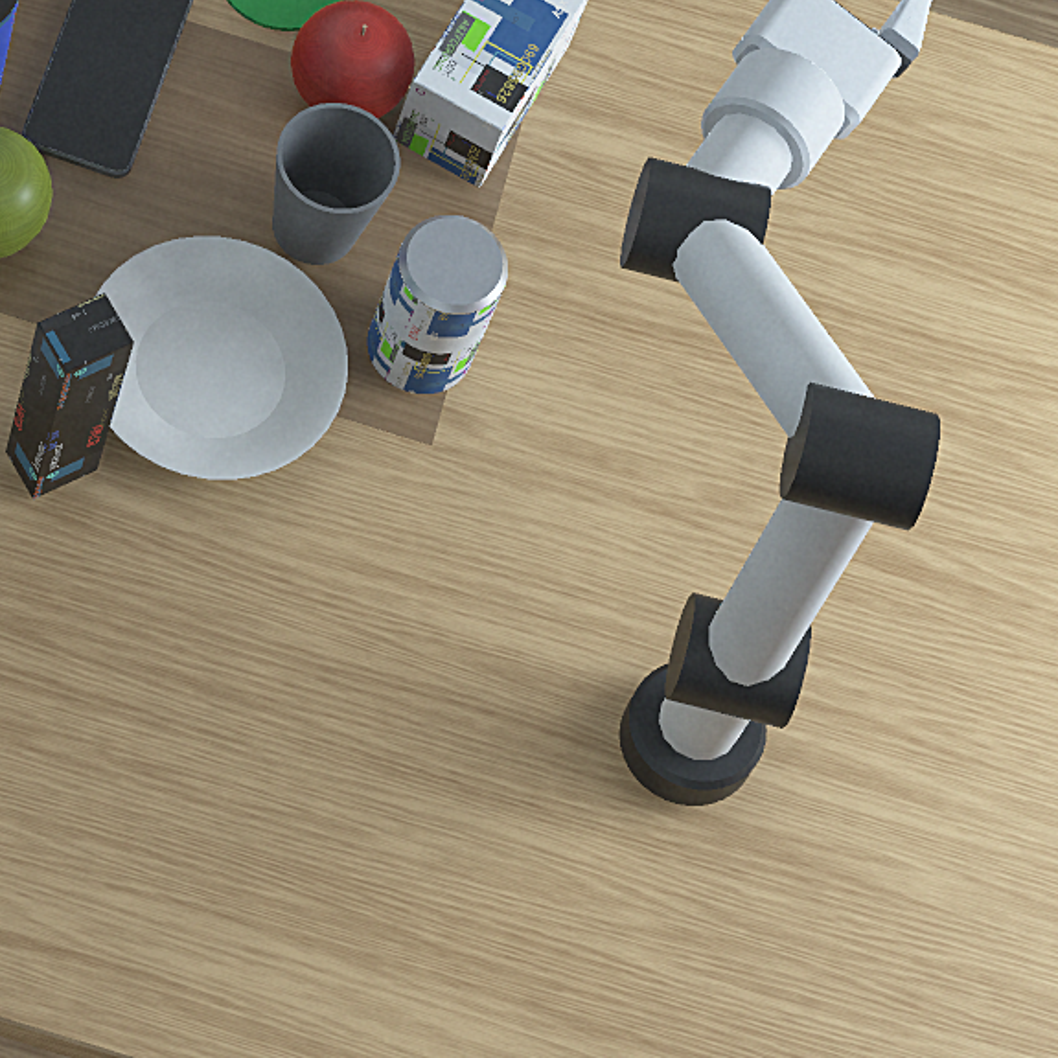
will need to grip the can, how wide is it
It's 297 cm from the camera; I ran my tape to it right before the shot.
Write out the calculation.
Depth = 297.0 cm (from the question)
Opposite edges: (387, 285), (486, 324)
Apparent size = sqrt((486 - 387)**2 + (324 - 285)**2) = 106 px
Focal length ~ 4980 px
Real size = depth * apparent size / focal length = 297.0 * 106 / 4980 = 6.3 cm
